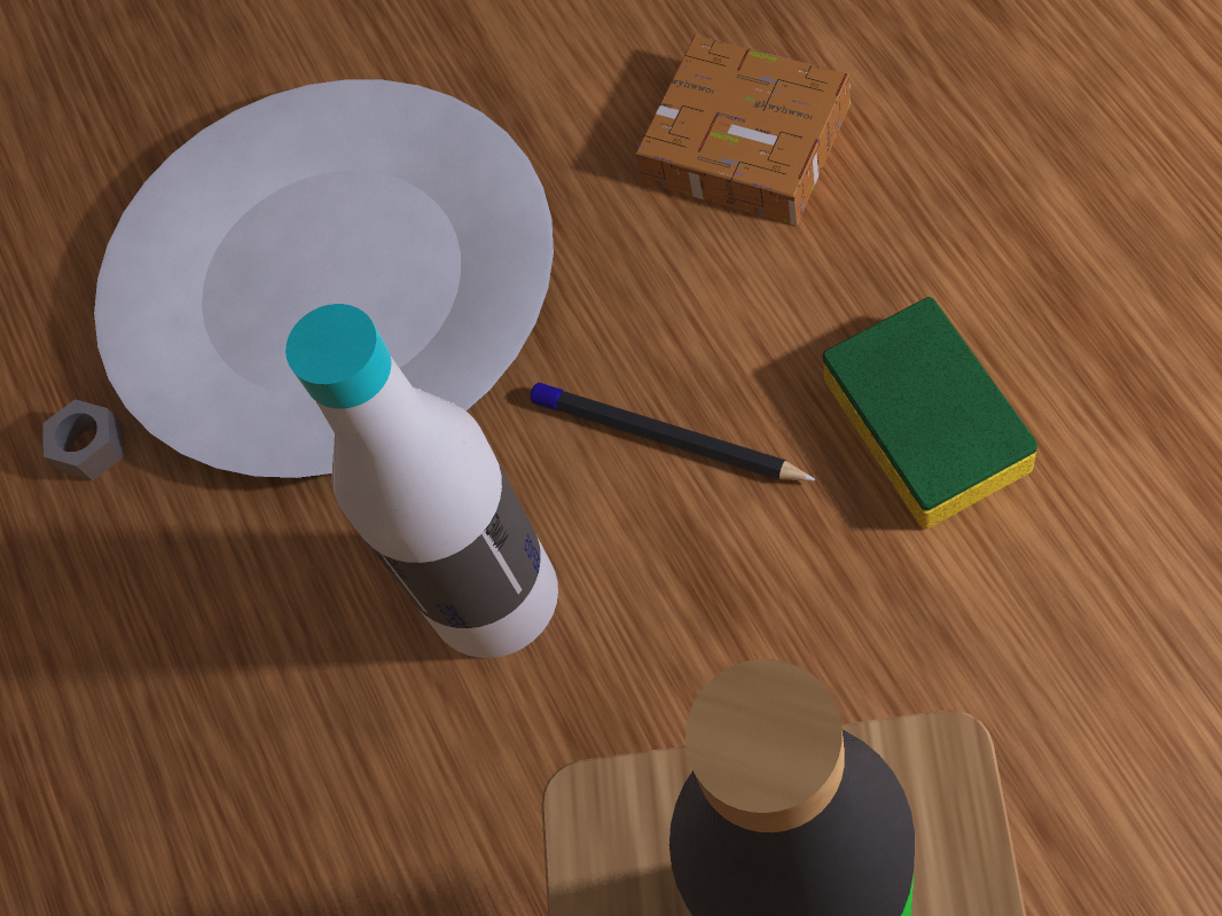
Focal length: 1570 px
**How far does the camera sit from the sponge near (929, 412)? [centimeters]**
70.6 centimeters

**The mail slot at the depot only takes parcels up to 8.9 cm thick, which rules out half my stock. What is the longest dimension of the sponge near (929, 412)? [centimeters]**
9.5 centimeters

